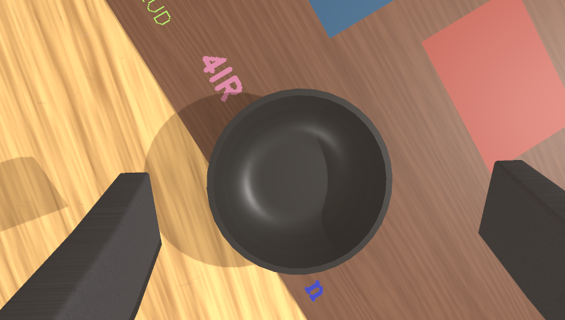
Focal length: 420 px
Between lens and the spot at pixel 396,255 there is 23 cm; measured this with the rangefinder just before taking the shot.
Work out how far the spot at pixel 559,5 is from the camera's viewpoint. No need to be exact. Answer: That's 23 cm.
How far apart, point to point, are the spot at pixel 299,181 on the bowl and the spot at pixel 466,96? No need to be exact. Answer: Straight line: 10 cm.
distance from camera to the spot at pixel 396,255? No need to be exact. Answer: It's 23 cm away.
